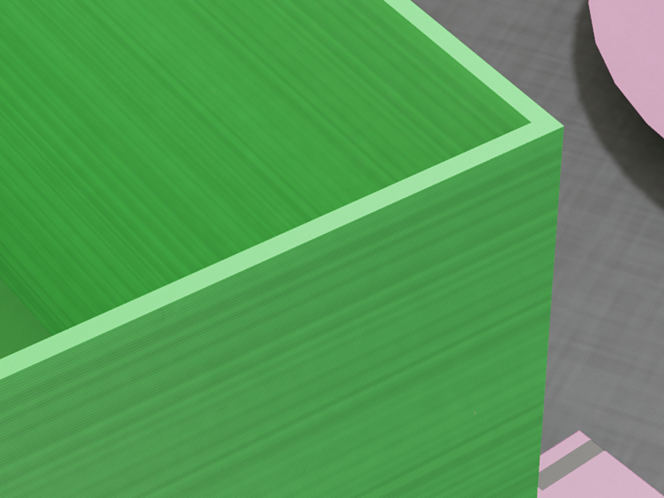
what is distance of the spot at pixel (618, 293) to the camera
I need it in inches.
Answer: 29.9 in
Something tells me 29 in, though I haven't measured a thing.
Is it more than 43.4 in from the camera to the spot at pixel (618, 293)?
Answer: No
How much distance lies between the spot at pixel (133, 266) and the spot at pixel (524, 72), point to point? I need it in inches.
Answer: 8.7 in
